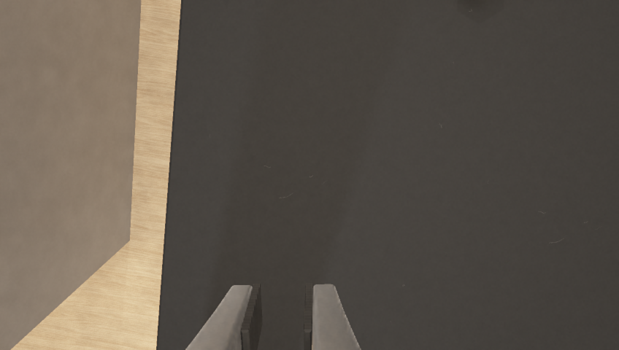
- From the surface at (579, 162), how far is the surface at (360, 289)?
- I'd say 15.9 cm.
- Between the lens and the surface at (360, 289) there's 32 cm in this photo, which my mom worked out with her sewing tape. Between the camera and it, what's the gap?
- 32 cm.
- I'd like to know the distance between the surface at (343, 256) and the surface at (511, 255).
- 11.9 cm
